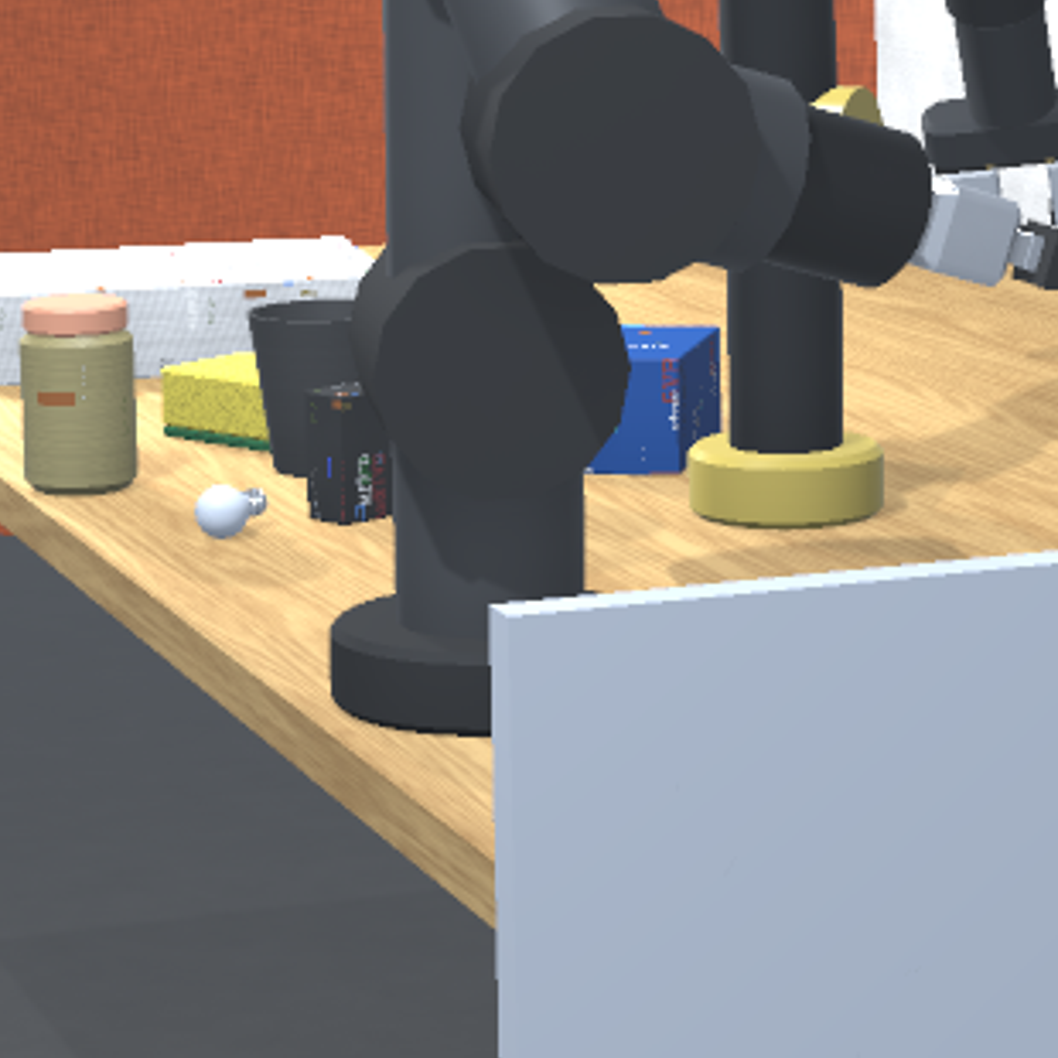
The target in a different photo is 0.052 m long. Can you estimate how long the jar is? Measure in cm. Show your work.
Depth ≈ 227.6 cm
Opposite edges: (74, 294), (82, 492)
Apparent size = √((82 - 74)² + (492 - 294)²) = 198 px
Focal length ≈ 4340 px
Real size = depth · apparent size / focal length = 227.6 · 198 / 4340 = 10.4 cm
